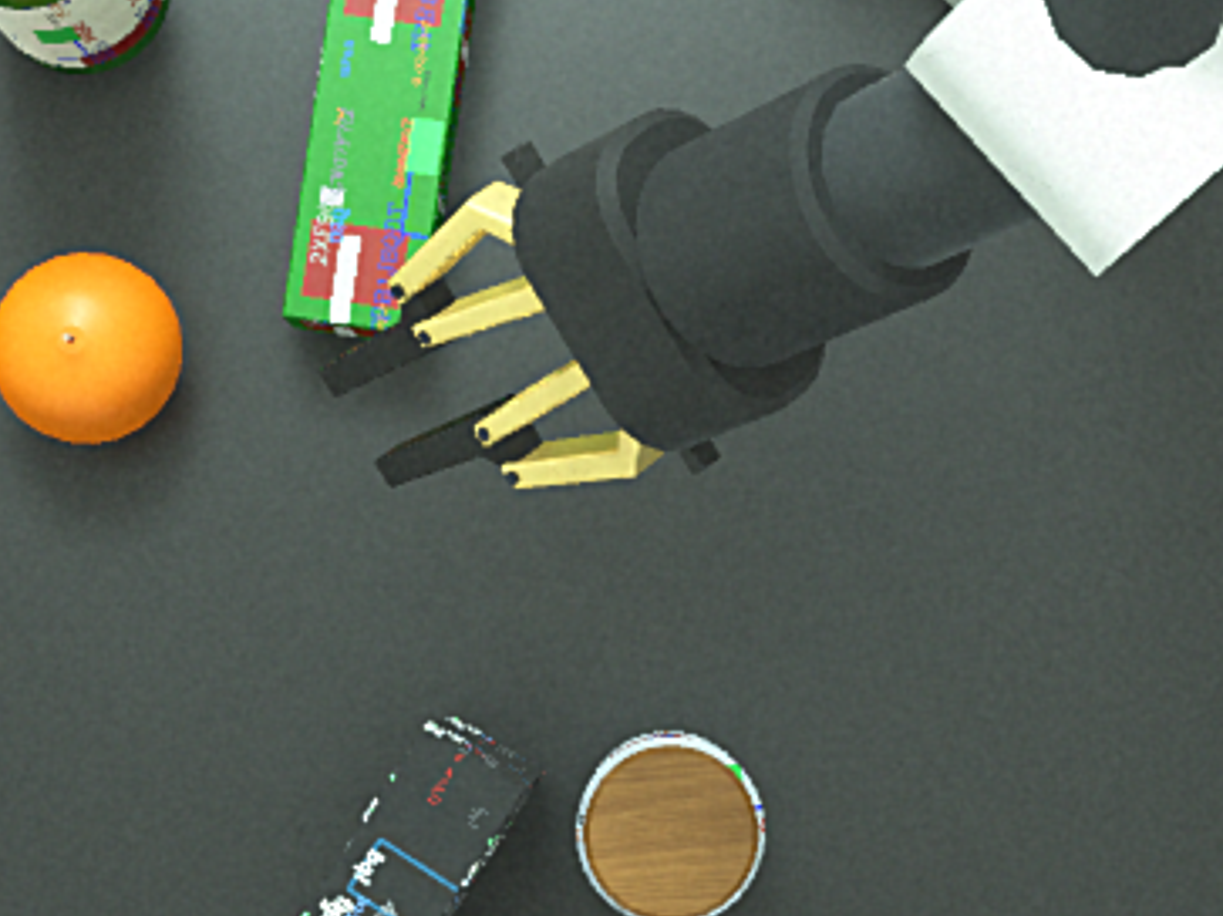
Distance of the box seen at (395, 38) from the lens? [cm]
115.3

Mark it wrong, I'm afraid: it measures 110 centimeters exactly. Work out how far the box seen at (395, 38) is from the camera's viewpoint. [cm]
110

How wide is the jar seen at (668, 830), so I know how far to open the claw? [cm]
5.6

